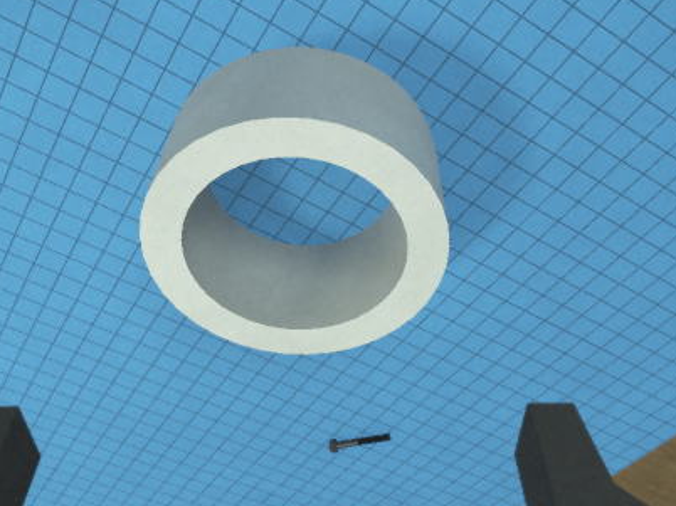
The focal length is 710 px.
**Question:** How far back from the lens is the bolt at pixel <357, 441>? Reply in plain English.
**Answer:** I'd estimate 0.384 m.

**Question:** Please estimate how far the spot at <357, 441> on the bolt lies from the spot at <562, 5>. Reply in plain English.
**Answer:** Around 0.246 m.

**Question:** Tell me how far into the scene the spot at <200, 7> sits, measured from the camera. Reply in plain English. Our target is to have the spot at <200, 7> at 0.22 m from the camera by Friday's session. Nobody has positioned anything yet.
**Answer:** I'd estimate 0.233 m.

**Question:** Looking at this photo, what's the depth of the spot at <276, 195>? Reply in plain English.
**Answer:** Approximately 0.284 m.

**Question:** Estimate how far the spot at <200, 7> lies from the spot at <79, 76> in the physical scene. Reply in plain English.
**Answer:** About 0.053 m apart.

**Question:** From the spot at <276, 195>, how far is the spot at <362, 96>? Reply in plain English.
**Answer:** It's about 0.072 m.

